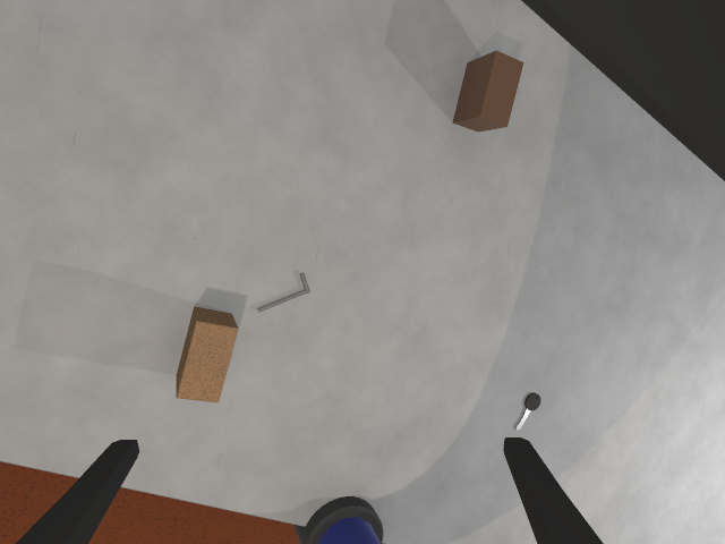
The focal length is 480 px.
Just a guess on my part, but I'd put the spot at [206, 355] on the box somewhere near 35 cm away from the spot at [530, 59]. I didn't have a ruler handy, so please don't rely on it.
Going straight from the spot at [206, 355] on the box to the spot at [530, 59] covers 45 cm.
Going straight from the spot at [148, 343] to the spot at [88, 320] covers 5 cm.
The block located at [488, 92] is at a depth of 46 cm.
